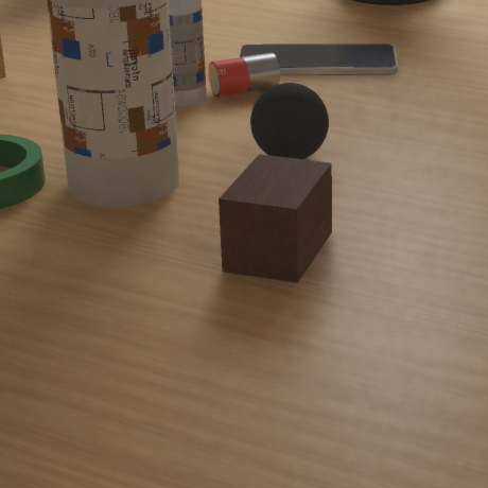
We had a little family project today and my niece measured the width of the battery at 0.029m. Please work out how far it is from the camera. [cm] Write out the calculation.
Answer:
True size = 2.9 cm (from the question)
Endpoints: (241, 58), (246, 91)
Apparent size = √((246 - 241)² + (91 - 58)²) = 33 px
Focal length ≈ 1190 px
Depth = focal length × true size / apparent size = 1190 × 2.9 / 33 = 104.6 cm
